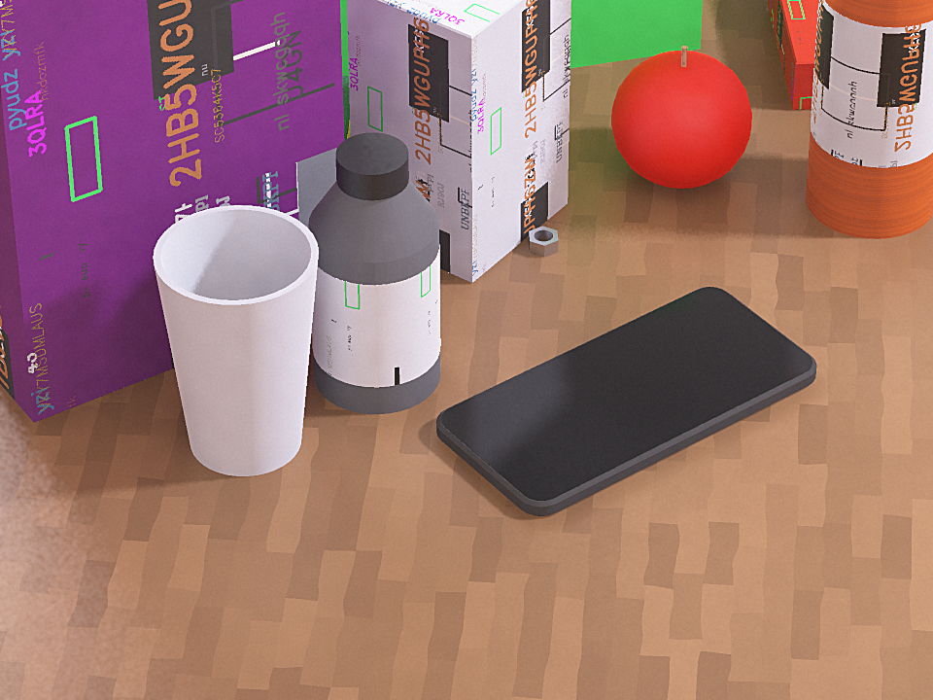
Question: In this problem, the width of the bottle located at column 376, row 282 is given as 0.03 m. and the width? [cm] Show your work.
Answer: True size ≈ 3.0 cm, as given
No estimate is needed, so the answer is 3.0 cm.
